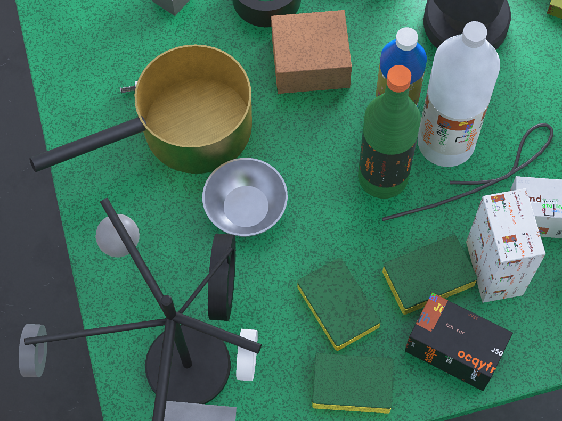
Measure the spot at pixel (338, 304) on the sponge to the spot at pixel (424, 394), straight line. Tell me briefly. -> Just about 0.17 m.
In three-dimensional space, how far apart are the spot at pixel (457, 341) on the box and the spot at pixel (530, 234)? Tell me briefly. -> About 0.18 m.
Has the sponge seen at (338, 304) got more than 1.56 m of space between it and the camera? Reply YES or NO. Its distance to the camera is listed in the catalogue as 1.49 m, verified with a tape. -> NO
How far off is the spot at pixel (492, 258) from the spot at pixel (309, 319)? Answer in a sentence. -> It comes to 0.25 m.
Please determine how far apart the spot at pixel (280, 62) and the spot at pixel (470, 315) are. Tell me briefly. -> 0.44 m
